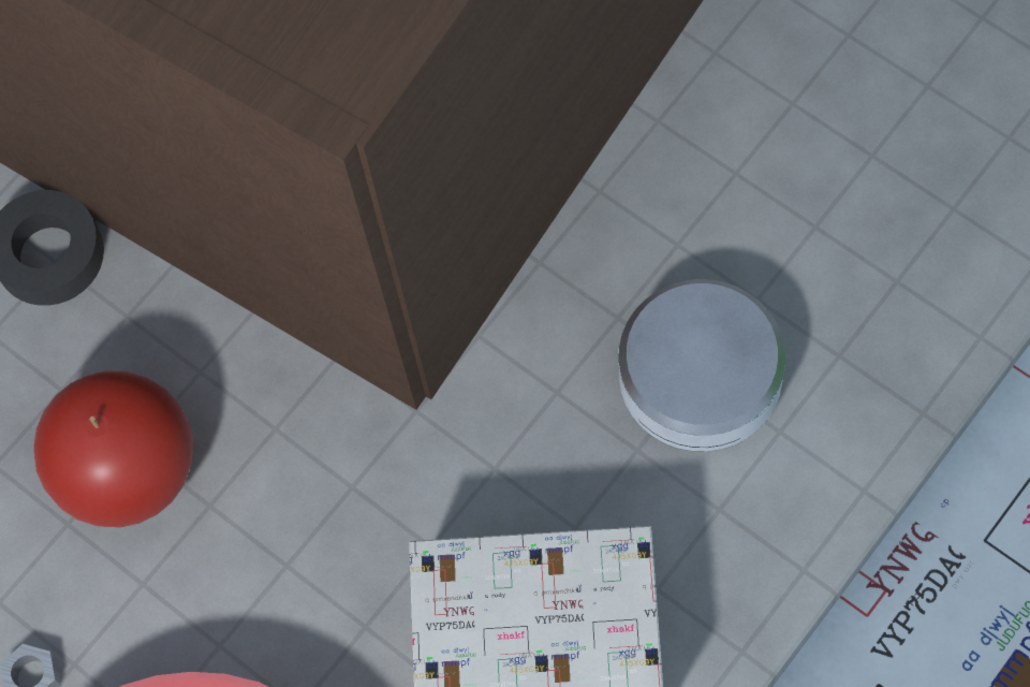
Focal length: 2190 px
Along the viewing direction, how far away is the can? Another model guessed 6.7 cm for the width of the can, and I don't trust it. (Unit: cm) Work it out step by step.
Real size: about 8.4 cm
Opposite edges: (619, 365), (784, 365)
Apparent size = 784 - 619 = 165 px
Distance = focal length * real size / apparent size = 2190 * 8.4 / 165 = 111.5 cm
